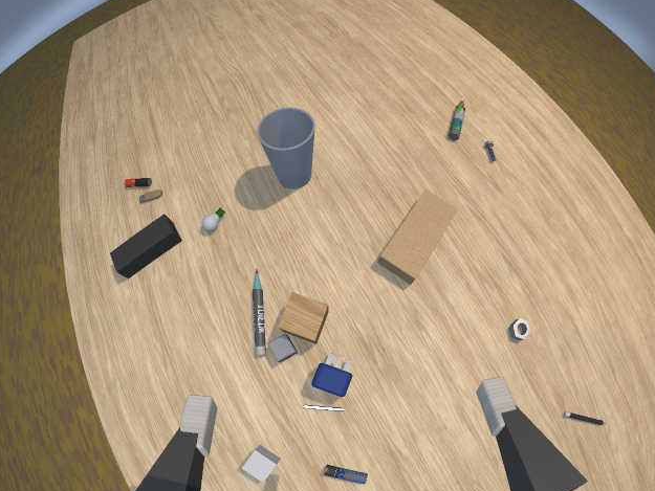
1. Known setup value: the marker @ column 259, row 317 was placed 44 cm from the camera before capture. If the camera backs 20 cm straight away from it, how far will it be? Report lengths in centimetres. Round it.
64 cm
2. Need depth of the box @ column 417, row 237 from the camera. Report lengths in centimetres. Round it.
~46 cm
